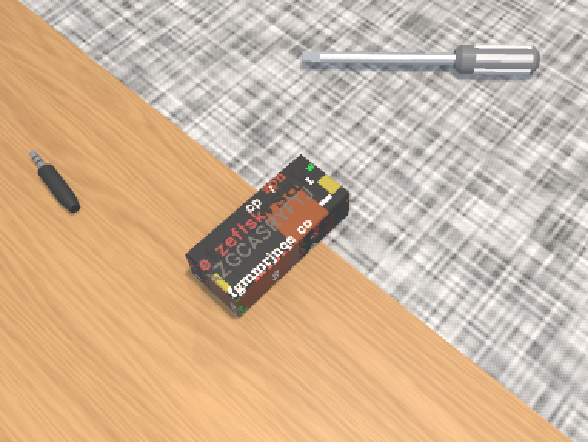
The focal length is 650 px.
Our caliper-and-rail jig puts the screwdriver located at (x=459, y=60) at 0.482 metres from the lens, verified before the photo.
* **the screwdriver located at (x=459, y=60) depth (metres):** 0.482
